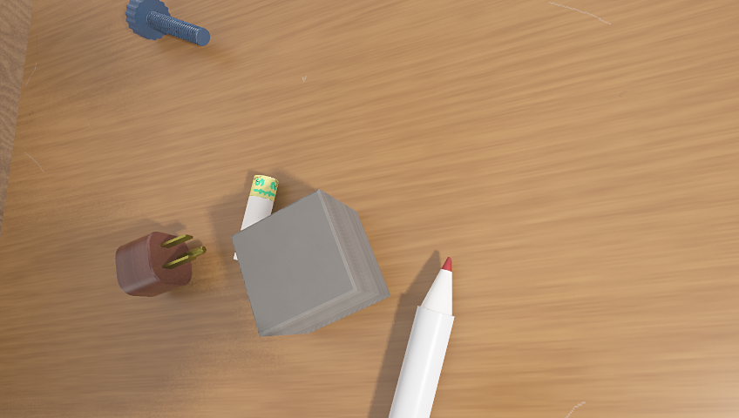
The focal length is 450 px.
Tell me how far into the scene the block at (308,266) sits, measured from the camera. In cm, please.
Along the camera's viewing axis, the block at (308,266) is 19 cm out.
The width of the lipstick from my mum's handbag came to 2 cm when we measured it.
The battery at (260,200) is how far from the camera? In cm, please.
In camera coordinates, the battery at (260,200) has a depth of 25 cm.
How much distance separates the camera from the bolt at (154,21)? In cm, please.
The range from the camera to the bolt at (154,21) is 31 cm.
